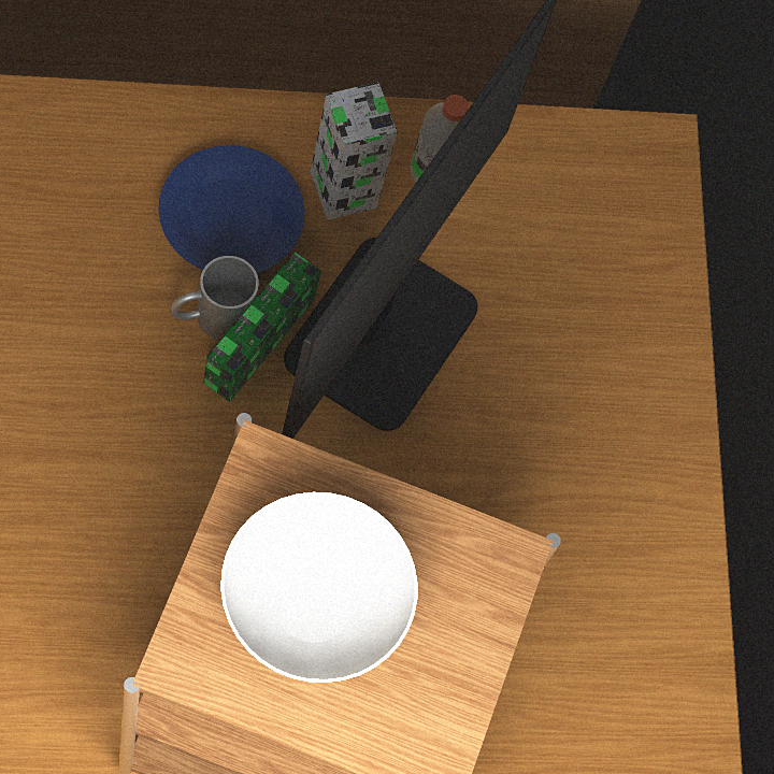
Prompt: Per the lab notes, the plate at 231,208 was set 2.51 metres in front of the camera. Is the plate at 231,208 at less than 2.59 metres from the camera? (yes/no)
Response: yes

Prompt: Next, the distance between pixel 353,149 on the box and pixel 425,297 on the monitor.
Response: 0.22 metres

